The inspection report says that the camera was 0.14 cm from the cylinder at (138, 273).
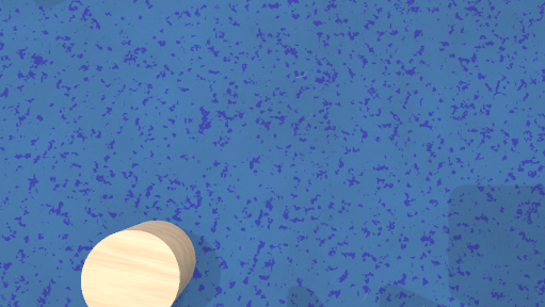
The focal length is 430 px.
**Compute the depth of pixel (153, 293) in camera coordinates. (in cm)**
15.1 cm.

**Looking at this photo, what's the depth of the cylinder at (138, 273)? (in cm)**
Roughly 15.1 cm. The 0.14 cm figure must have the wrong number or unit.

